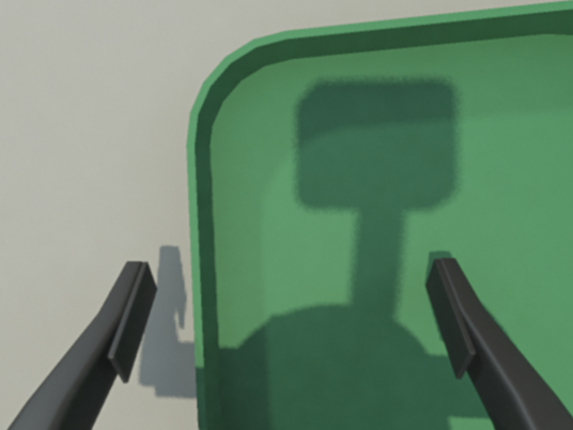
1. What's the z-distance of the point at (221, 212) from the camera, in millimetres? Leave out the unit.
136
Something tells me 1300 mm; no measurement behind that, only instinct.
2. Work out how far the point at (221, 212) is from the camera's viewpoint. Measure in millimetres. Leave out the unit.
136
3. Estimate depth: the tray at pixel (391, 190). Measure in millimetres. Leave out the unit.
129
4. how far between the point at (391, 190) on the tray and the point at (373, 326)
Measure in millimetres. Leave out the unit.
44
